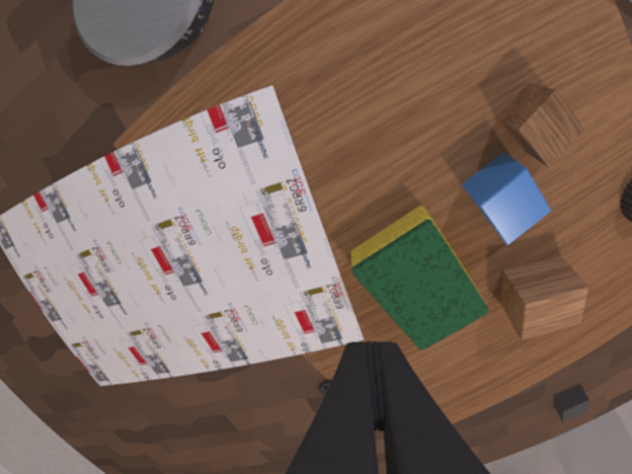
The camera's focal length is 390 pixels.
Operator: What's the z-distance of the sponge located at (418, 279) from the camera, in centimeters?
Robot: ~25 cm.
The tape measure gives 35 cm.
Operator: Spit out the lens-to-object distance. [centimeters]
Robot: 35 cm.
